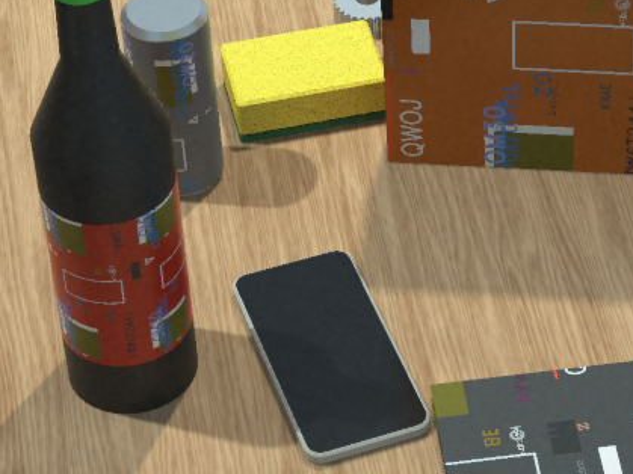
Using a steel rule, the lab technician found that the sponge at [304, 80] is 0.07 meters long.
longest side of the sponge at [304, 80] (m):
0.07
